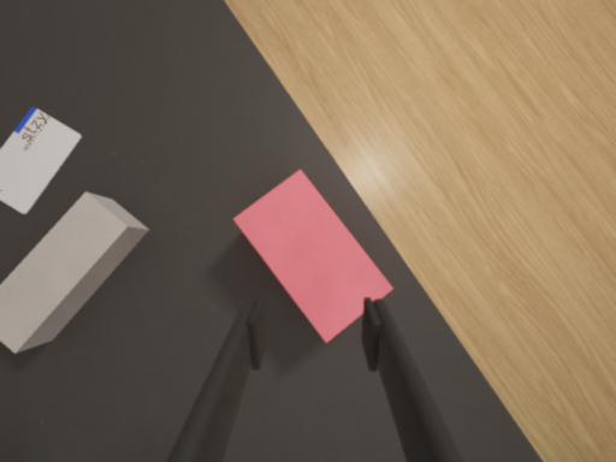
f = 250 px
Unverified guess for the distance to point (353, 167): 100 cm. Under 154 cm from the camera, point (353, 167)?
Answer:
Yes
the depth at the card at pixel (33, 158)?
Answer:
23 cm
